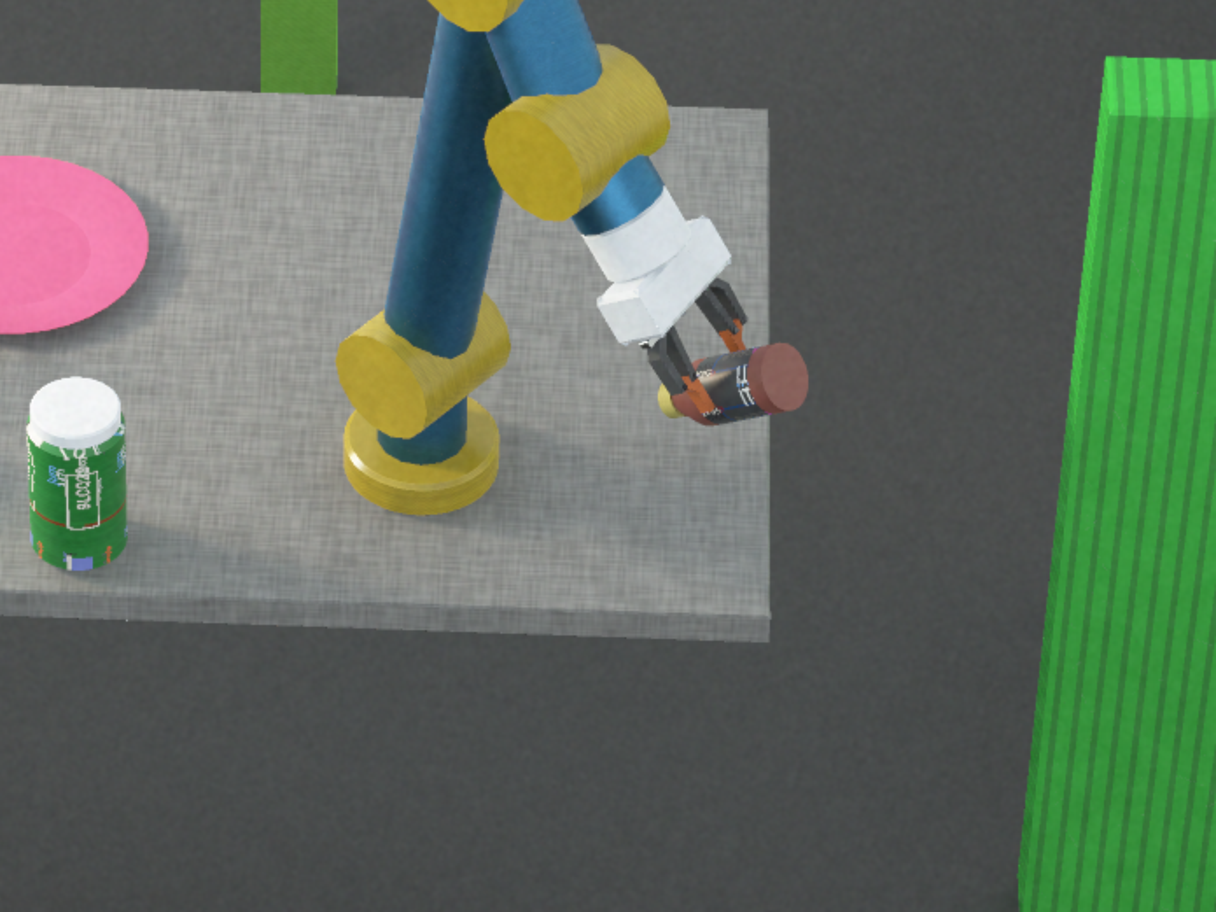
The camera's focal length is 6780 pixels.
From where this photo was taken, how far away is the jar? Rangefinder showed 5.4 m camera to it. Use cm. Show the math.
Distance from the camera: about 540.0 cm (given)
Answer: 540.0 cm
